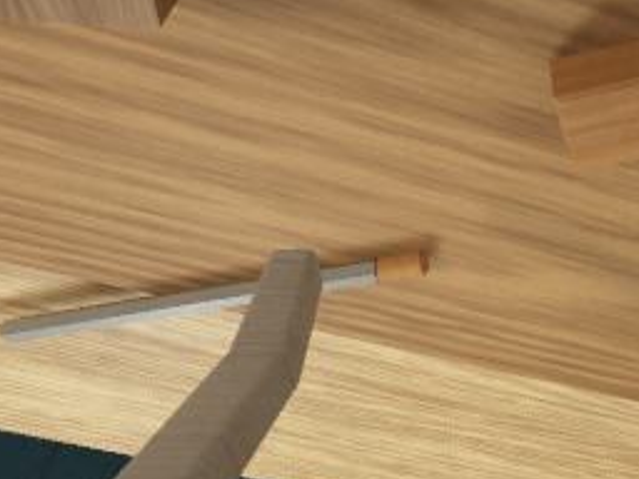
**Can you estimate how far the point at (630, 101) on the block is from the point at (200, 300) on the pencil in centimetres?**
13.5

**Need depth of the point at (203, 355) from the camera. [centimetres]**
27.1

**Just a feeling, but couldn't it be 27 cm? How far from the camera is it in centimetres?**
27.1

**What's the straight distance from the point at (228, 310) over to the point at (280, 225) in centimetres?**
4.2

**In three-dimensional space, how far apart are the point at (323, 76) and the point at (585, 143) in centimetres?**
6.2

